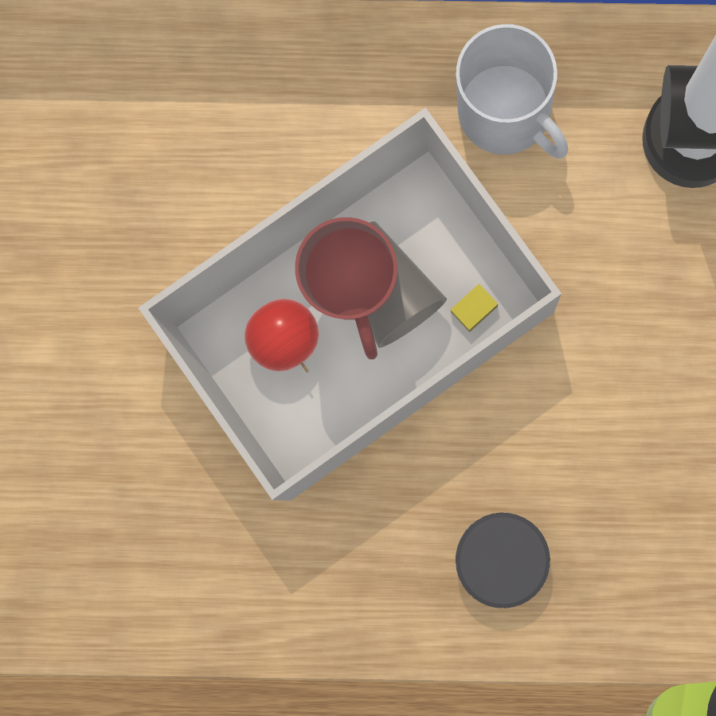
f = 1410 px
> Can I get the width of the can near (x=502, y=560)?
roughly 0.08 m
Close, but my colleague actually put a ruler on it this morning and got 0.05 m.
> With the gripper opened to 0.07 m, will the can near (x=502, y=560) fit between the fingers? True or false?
true
